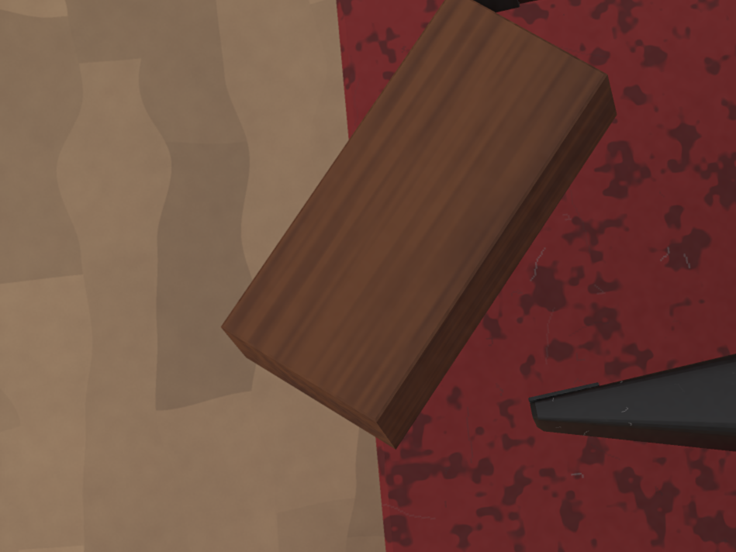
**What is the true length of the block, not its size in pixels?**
0.089 m

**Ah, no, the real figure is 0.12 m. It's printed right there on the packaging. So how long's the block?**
0.12 m

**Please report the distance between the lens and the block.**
0.686 m

